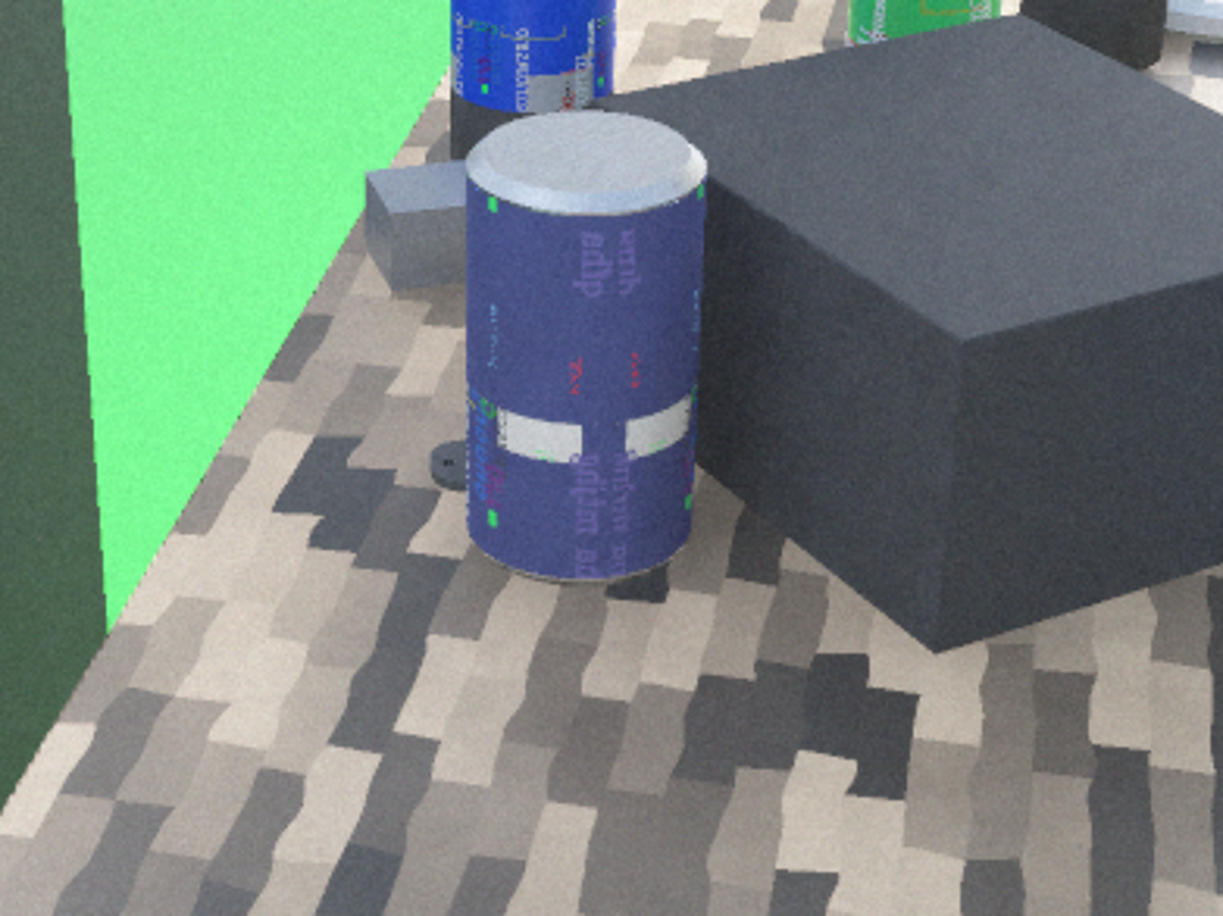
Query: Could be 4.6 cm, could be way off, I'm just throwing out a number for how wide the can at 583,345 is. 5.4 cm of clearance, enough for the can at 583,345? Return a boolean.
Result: False
